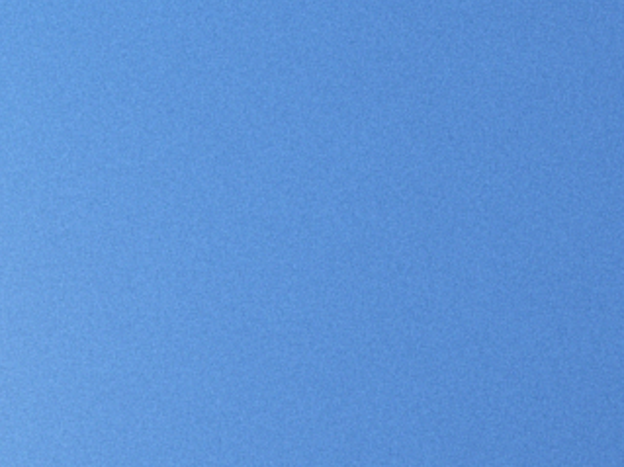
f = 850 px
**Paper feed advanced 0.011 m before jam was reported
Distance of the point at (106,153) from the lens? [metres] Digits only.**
0.36

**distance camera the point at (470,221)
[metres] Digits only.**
0.34

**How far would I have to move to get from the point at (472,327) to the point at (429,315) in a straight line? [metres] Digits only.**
0.02

